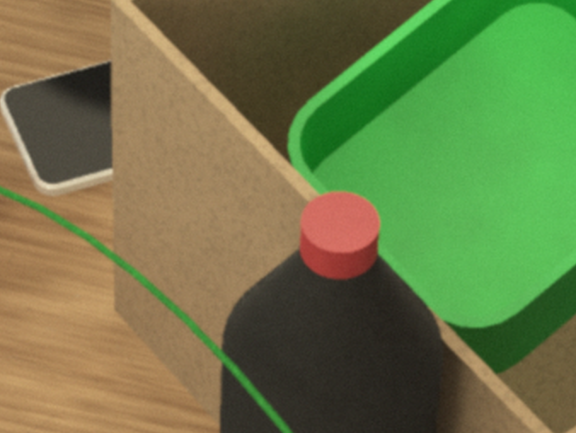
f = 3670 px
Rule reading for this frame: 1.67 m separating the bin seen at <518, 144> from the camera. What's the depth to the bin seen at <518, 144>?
That's 1.67 m.
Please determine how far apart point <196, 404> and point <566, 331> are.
I get 0.18 m.
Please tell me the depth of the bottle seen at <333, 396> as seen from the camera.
That's 1.42 m.
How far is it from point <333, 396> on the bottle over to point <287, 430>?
0.04 m
